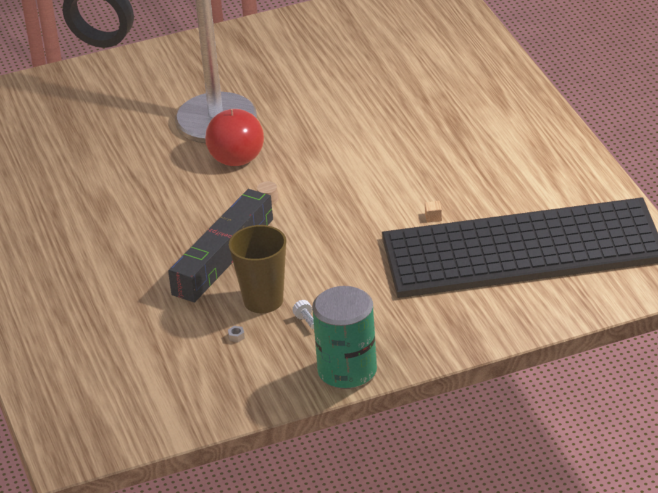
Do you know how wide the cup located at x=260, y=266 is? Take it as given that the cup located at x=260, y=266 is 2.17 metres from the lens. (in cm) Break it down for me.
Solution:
Depth ≈ 217.0 cm (your figure)
Opposite edges: (235, 269), (284, 269)
Apparent size = 284 - 235 = 49 px
Focal length ≈ 2210 px
True size = depth * apparent size / focal length = 217.0 * 49 / 2210 = 4.8 cm
